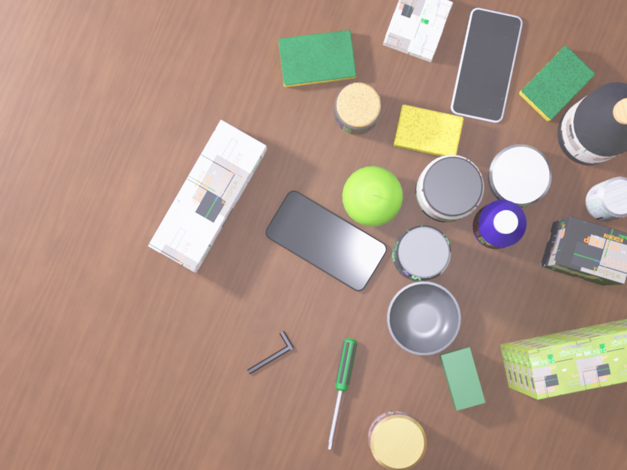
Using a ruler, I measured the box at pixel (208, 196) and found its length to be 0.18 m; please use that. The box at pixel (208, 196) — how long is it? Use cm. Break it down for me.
Actual span ≈ 18.0 cm (as stated)
No estimate is needed, so the answer is 18.0 cm.
